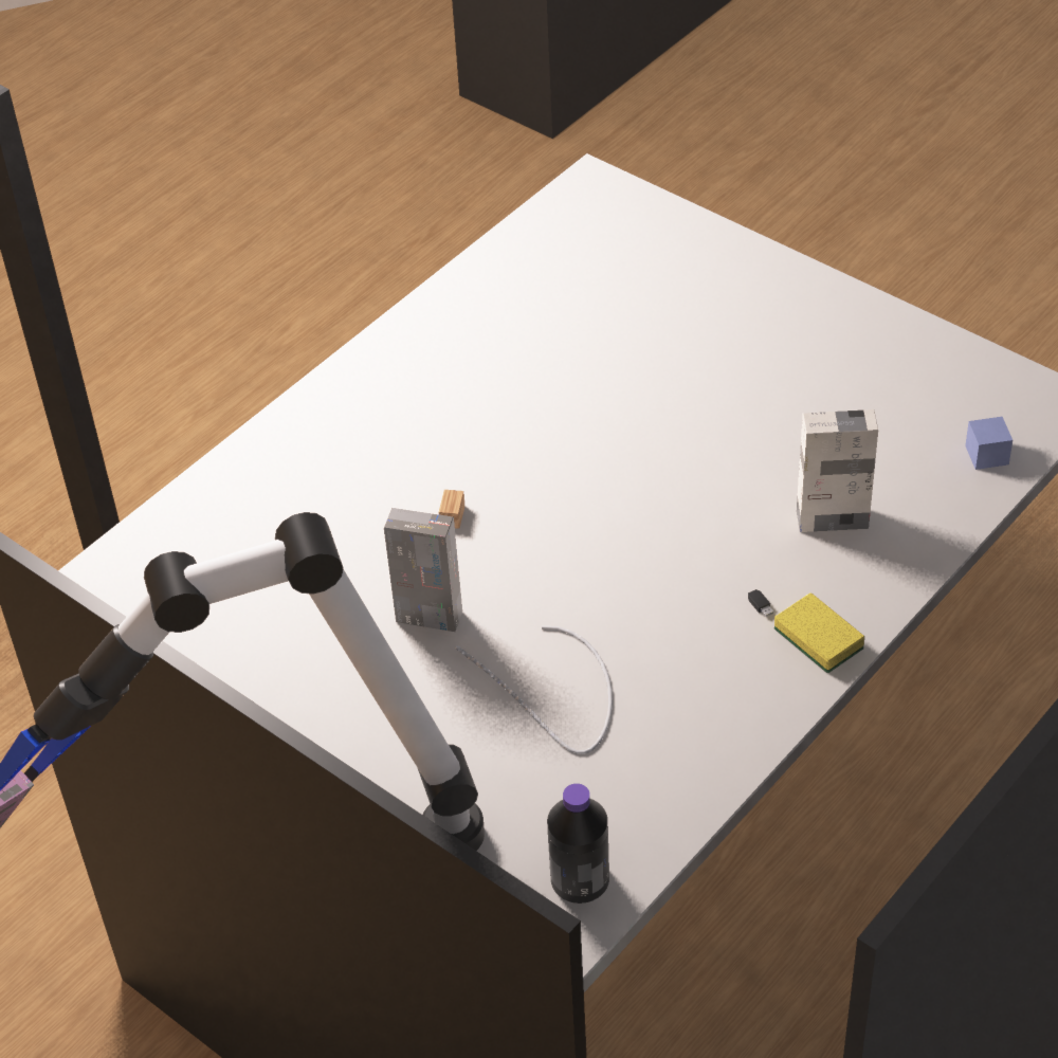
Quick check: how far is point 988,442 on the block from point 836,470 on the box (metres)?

0.25

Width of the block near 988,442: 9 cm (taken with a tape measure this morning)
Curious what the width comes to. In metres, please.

0.09

